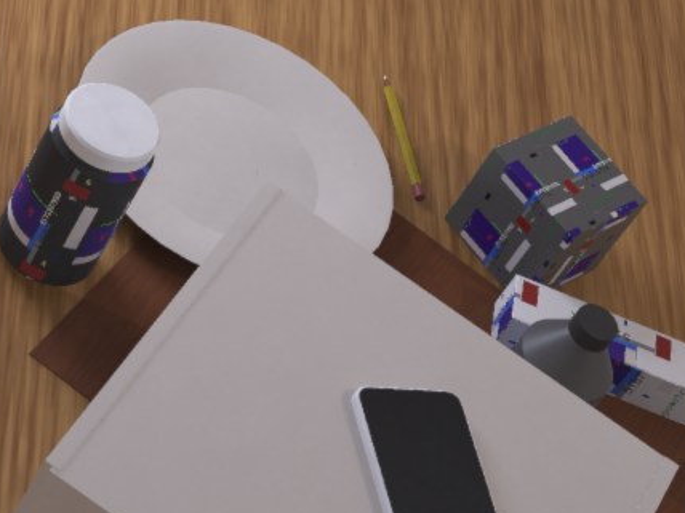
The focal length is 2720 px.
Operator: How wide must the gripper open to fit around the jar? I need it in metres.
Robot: 0.07 metres
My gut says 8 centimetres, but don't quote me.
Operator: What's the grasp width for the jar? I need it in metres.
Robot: 0.07 metres
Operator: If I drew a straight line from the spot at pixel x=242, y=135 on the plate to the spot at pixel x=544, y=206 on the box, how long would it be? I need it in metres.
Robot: 0.22 metres
